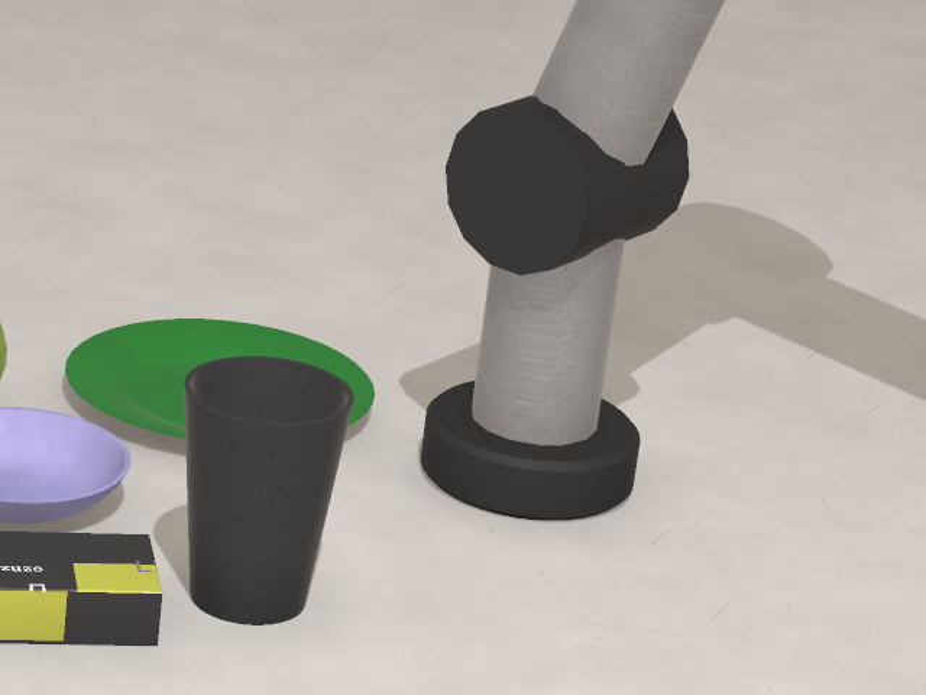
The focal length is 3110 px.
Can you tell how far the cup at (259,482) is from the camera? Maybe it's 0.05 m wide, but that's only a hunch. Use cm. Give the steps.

True span ~ 7.0 cm
Endpoints: (187, 490), (332, 490)
Span in pixels = 332 - 187 = 145 px
Depth = focal length * true span / span in pixels = 3110 * 7.0 / 145 = 150.1 cm
